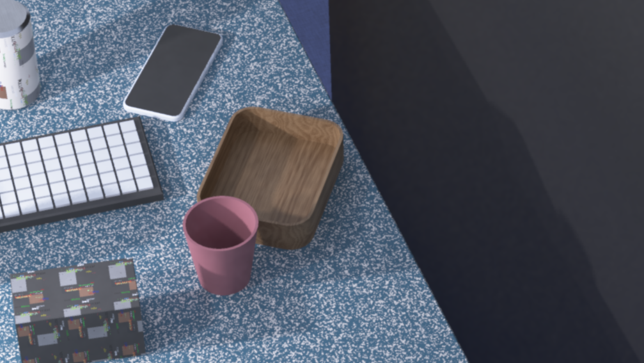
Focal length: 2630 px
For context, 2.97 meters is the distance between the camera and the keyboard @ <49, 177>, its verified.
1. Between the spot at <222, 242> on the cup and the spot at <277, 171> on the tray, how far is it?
0.14 meters
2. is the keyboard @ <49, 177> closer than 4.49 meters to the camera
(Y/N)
Y
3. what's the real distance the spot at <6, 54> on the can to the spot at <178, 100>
0.21 meters
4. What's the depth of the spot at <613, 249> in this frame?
2.87 meters
